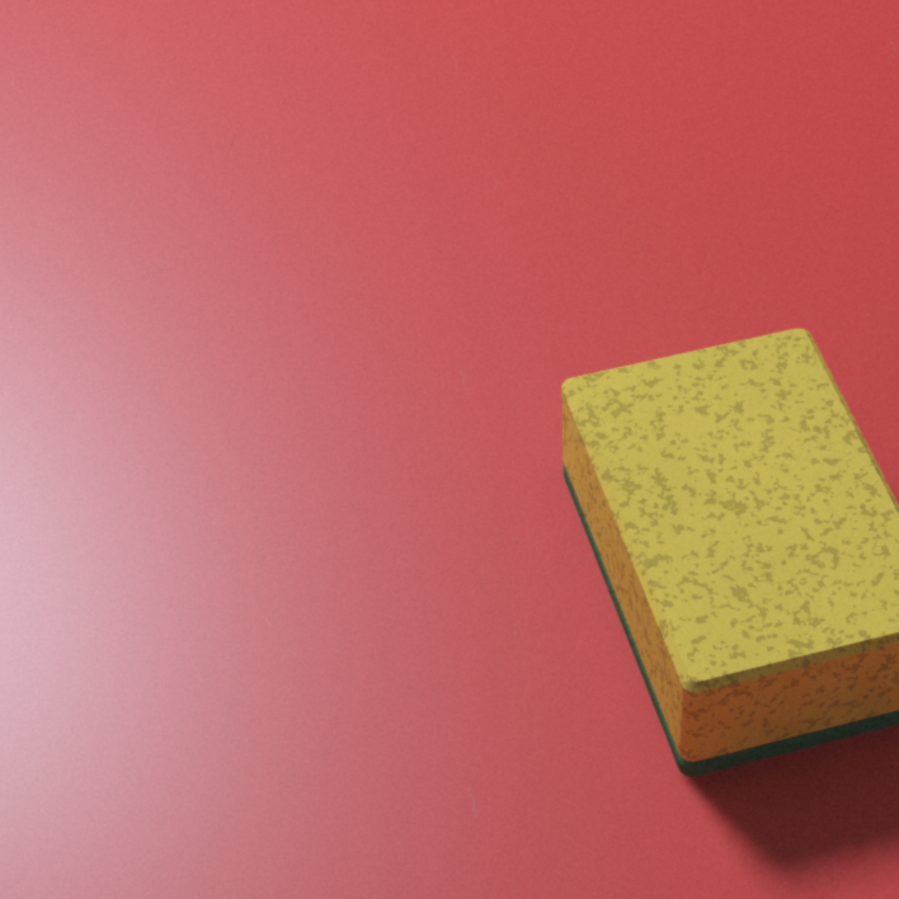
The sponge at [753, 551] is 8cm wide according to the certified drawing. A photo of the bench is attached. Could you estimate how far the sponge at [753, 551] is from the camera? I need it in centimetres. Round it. about 61cm
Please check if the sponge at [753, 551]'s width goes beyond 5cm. yes
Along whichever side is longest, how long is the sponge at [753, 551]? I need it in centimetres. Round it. about 12cm
